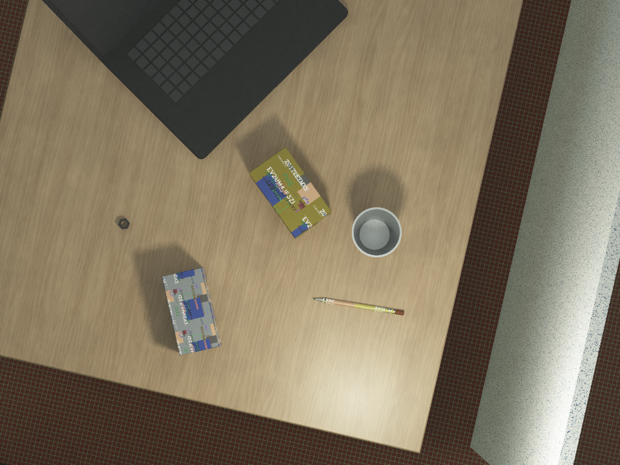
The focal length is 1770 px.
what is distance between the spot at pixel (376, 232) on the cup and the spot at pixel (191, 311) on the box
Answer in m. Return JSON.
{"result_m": 0.3}
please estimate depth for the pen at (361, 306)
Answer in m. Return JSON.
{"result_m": 2.8}
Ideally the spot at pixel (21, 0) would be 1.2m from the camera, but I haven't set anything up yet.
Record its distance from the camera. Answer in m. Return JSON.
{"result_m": 3.5}
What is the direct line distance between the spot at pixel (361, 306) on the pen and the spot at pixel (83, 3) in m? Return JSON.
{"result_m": 0.6}
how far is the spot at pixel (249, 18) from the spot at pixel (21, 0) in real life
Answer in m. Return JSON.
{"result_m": 0.8}
